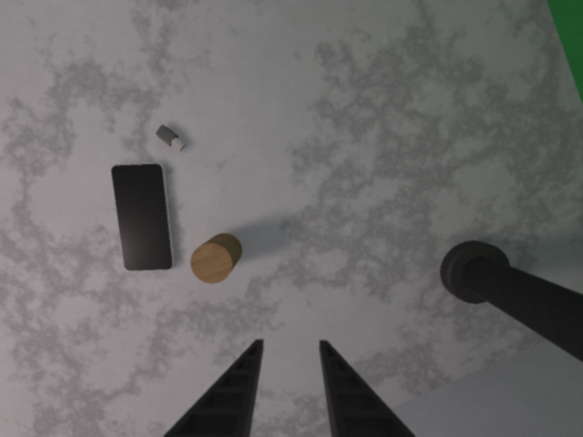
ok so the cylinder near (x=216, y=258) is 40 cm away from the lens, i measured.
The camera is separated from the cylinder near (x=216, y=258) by 40 cm.
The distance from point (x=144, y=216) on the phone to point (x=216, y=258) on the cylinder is 17.5 cm.
